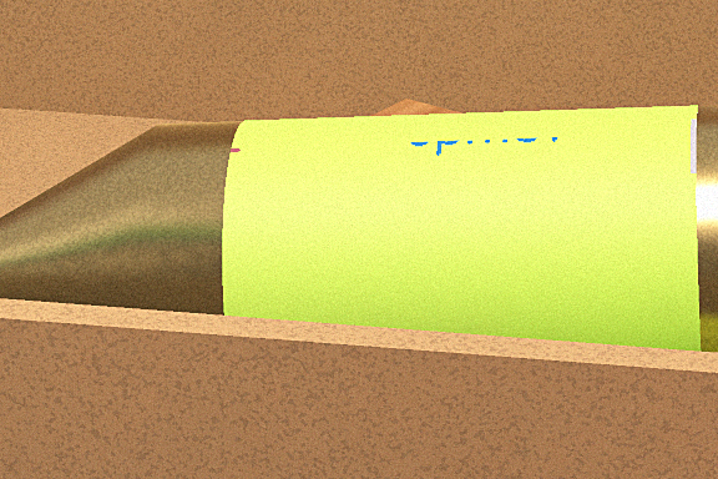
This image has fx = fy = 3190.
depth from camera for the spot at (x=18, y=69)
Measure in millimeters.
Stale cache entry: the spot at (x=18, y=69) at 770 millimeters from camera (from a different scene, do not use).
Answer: 888 millimeters
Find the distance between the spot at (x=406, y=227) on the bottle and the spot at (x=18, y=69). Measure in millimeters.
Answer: 306 millimeters
